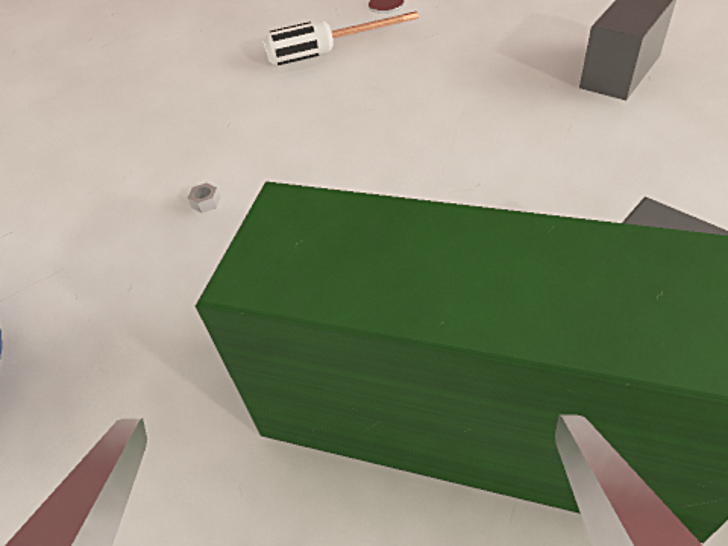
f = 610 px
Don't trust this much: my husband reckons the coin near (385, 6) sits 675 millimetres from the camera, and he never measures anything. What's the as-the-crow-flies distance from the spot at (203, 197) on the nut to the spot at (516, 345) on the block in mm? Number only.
204
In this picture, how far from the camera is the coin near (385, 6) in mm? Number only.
402
